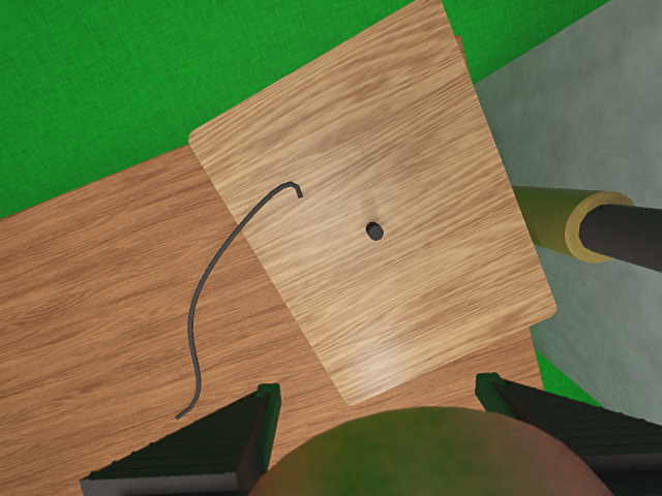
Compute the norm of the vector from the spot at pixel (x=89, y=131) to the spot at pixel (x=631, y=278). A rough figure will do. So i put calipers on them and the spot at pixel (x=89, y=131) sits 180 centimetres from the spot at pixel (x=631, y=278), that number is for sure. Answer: 180 centimetres
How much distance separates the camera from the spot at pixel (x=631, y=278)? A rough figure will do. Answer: 68 centimetres
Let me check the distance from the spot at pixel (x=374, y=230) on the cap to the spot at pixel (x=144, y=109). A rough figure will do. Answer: 126 centimetres
